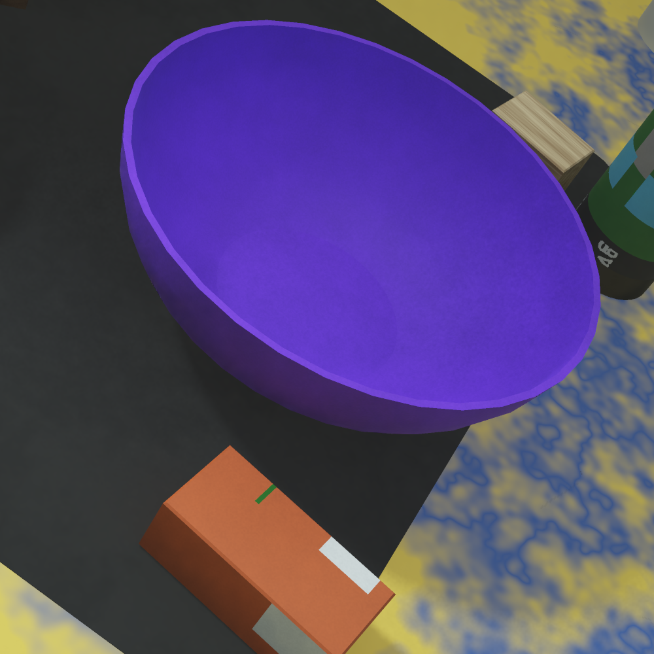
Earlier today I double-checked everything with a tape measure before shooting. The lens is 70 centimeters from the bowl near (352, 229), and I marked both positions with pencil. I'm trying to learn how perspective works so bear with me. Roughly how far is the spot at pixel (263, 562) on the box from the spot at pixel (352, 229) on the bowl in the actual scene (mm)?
Around 230mm
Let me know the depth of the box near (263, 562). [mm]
Around 519mm
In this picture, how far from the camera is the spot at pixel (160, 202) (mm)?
Around 630mm
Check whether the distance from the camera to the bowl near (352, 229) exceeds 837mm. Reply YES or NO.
NO
